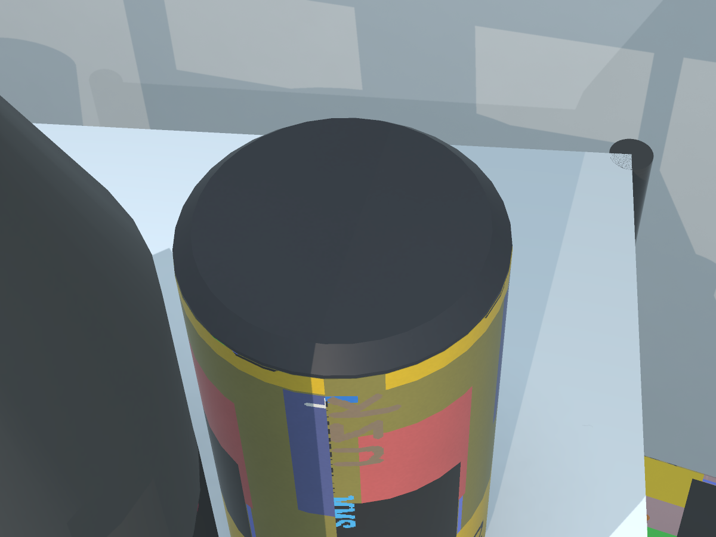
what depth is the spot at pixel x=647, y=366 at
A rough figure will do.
1.05 meters
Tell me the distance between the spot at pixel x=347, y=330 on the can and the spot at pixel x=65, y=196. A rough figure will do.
0.1 meters
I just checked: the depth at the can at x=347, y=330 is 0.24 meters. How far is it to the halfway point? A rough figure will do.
0.12 meters
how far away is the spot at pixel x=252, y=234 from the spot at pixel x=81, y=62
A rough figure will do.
0.83 meters
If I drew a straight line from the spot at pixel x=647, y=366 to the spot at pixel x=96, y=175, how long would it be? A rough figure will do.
0.71 meters
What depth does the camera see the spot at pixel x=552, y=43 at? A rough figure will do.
0.85 meters
